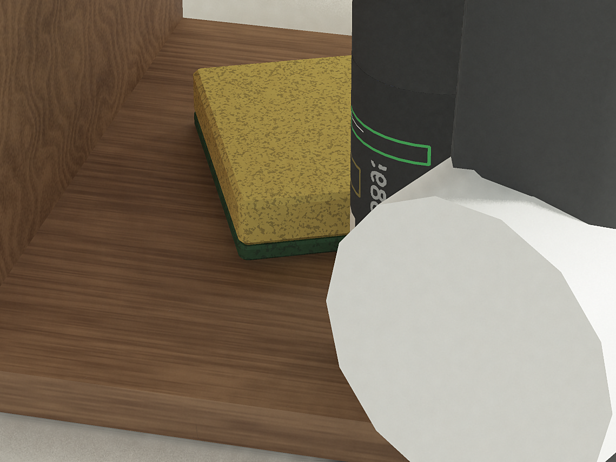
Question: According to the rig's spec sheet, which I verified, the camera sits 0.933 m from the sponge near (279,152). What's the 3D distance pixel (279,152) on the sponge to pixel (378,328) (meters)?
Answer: 0.269 m.

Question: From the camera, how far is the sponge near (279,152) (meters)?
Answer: 0.933 m.

